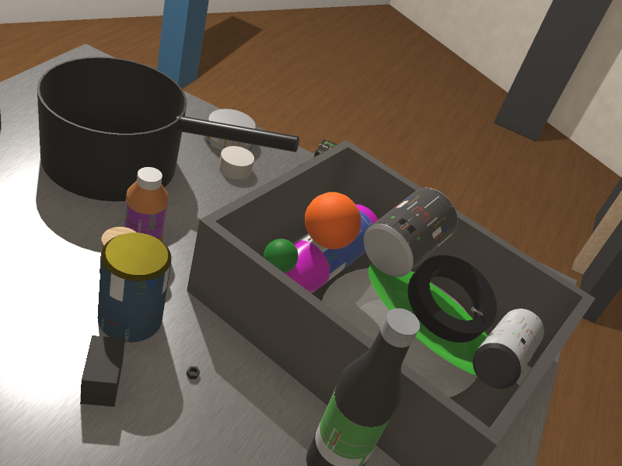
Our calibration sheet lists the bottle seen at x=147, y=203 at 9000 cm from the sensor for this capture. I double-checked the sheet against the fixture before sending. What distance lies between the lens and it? About 85.3 cm, going by the photo. Is 9000 cm a typo?
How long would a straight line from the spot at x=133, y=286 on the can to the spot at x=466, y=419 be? Straight line: 36.5 cm.
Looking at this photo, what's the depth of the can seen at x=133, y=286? Depth: 72.2 cm.
